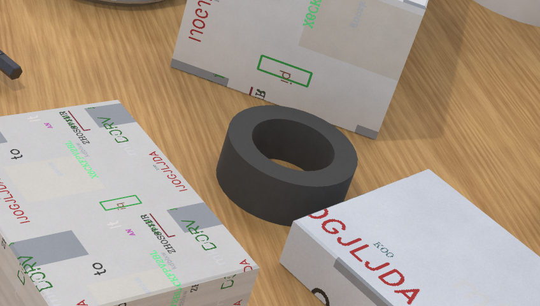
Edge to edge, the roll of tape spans 49 mm.
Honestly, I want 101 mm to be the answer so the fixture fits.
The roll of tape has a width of 49 mm.
